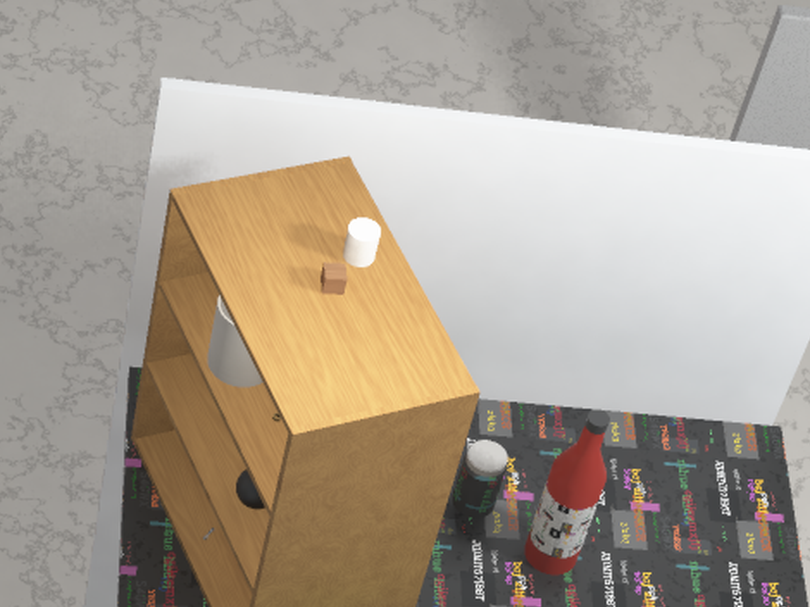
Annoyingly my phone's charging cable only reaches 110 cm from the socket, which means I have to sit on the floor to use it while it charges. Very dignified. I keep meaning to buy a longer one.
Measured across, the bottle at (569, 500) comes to 7 cm.
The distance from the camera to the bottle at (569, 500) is 371 cm.
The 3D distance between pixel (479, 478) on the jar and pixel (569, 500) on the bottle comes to 15 cm.
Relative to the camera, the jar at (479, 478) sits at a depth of 380 cm.
